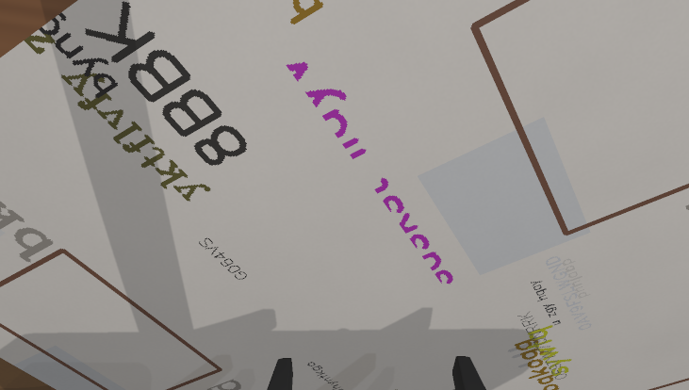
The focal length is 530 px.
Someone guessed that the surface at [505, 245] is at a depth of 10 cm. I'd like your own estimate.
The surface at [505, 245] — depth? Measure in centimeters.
13.8 cm.
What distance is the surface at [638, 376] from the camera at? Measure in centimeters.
17.7 cm.
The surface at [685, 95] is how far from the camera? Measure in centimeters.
11.2 cm.
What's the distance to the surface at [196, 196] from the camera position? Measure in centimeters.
12.7 cm.
